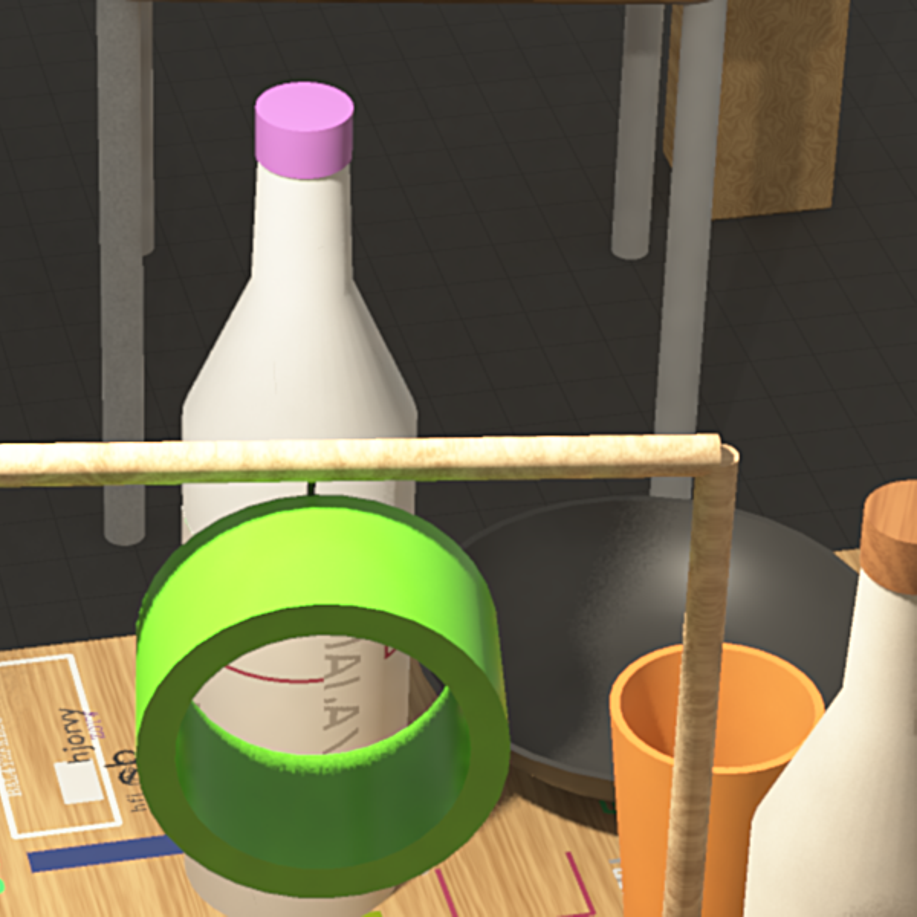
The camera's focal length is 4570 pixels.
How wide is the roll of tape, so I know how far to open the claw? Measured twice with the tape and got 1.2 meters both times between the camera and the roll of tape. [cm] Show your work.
Distance = 120.0 cm (as stated)
Opposite edges: (136, 696), (505, 696)
Size in pixels = 505 − 136 = 369 px
Real size = distance × size in pixels ÷ focal length = 120.0 × 369 ÷ 4570 = 9.7 cm
